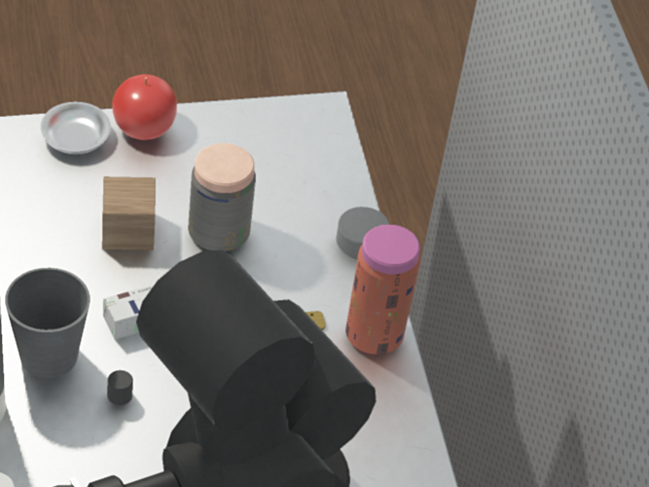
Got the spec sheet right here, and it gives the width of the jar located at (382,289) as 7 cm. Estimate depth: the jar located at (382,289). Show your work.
Actual span = 7.0 cm (from the question)
Opposite edges: (353, 283), (411, 295)
Apparent span = sqrt((411 - 353)**2 + (295 - 283)**2) = 59 px
Focal length ~ 1880 px
Depth = focal length * actual span / apparent span = 1880 * 7.0 / 59 = 223.1 cm
